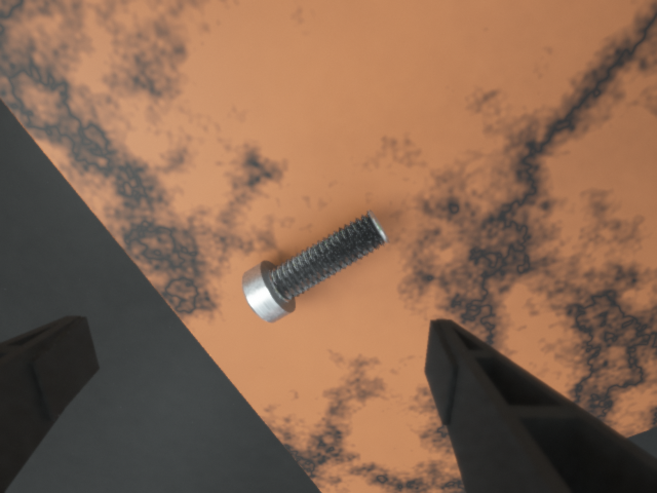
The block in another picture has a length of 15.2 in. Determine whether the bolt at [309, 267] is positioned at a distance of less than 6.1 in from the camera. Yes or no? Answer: No
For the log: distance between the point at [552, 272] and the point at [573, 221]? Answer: 1.2 in
